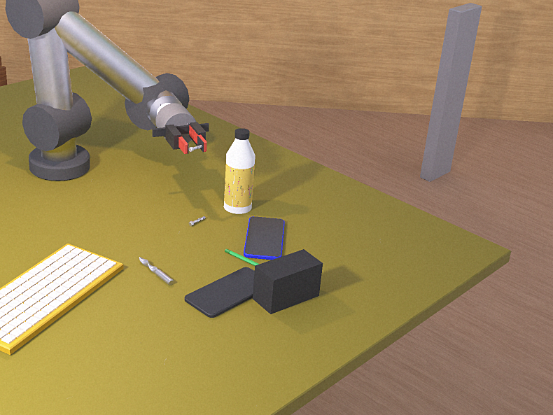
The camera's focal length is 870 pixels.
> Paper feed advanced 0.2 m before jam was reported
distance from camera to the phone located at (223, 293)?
1.55 m.
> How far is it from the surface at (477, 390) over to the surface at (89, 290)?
Somewhere around 1.6 m.
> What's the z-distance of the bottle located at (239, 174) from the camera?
It's 1.78 m away.
